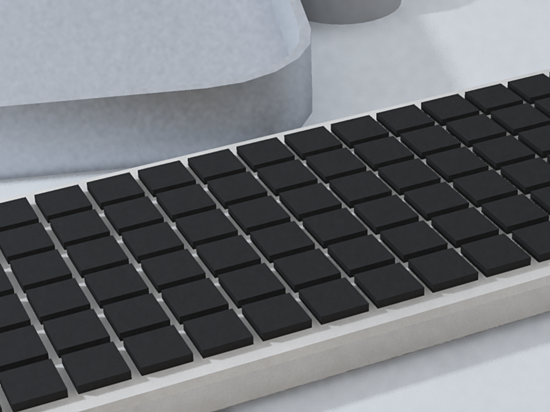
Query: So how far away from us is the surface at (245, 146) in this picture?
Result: The camera is separated from the surface at (245, 146) by 21 in.
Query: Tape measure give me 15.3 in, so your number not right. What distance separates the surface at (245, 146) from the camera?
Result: The z-distance from the camera to the surface at (245, 146) is 15.3 in.
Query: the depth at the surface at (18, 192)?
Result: Relative to the camera, the surface at (18, 192) sits at a depth of 15.6 in.
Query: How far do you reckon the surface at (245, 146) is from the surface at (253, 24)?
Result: The direct distance between the surface at (245, 146) and the surface at (253, 24) works out to 4.1 in.
